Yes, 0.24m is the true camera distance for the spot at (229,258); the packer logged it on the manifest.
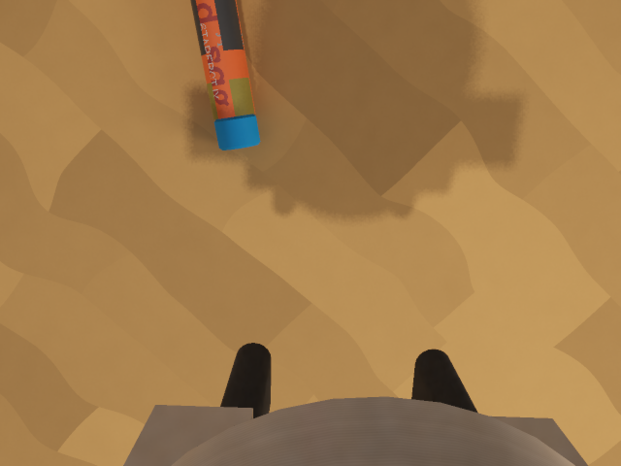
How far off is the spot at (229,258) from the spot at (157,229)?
About 0.038m.
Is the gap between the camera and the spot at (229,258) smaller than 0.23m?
Nope.
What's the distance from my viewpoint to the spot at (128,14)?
About 0.211m.
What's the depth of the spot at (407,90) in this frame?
About 0.22m.
